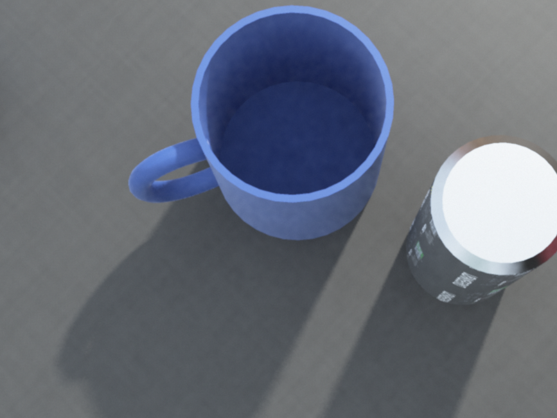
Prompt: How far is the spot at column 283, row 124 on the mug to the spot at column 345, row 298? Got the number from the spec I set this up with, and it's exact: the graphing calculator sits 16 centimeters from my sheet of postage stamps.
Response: ~9.1 centimeters

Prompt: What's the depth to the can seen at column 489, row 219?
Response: ~42 centimeters

